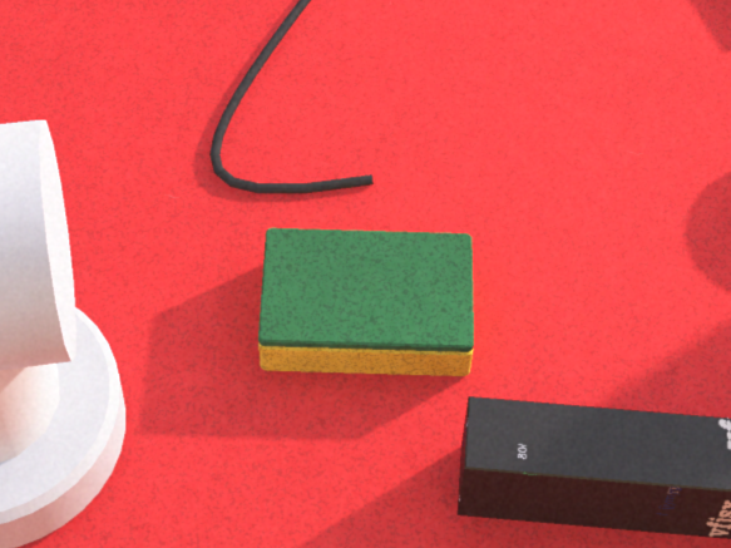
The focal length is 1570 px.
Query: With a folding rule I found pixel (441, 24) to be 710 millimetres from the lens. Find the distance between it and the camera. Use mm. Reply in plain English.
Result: The distance from the camera to pixel (441, 24) is 710 millimetres.
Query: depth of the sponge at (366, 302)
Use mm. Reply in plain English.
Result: Relative to the camera, the sponge at (366, 302) sits at a depth of 598 millimetres.
